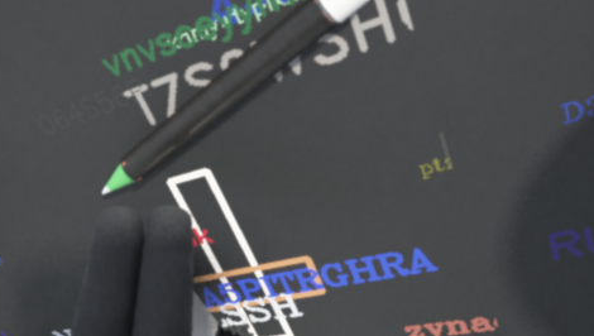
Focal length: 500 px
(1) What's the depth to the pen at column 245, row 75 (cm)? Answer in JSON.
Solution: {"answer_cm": 11}
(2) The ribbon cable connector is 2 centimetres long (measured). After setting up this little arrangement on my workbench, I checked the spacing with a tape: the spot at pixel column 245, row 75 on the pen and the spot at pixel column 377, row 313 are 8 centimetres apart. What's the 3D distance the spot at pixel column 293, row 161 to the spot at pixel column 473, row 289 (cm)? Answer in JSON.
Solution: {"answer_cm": 6}
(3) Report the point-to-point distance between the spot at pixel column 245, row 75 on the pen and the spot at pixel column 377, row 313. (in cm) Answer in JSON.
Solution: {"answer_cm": 8}
